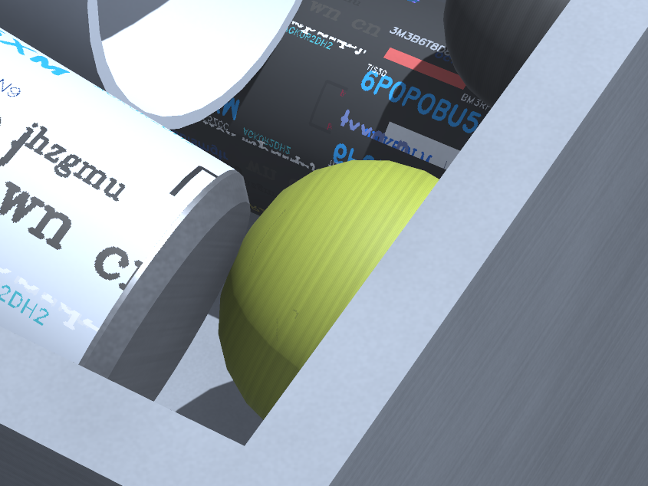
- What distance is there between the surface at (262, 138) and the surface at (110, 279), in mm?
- 109 mm
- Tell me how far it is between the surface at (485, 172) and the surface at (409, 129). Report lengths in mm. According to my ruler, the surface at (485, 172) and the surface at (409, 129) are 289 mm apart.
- 289 mm
